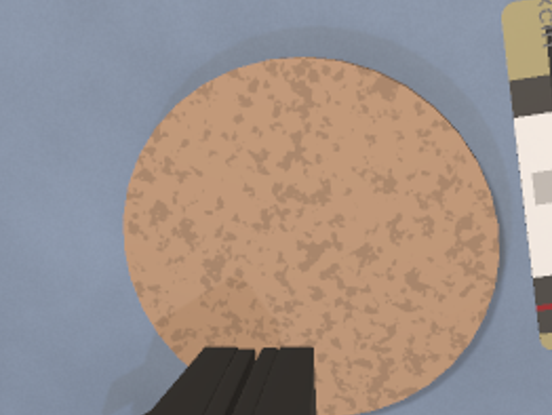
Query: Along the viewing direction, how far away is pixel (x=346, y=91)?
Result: 163 mm
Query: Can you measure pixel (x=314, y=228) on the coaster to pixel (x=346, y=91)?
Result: 34 mm
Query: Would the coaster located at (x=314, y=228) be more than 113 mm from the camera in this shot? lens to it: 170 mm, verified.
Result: yes
